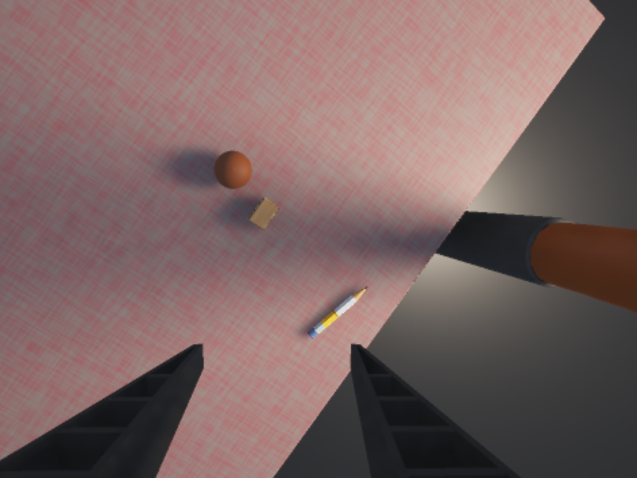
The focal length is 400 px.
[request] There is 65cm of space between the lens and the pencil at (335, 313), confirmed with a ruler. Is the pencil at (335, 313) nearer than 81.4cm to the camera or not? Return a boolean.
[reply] True
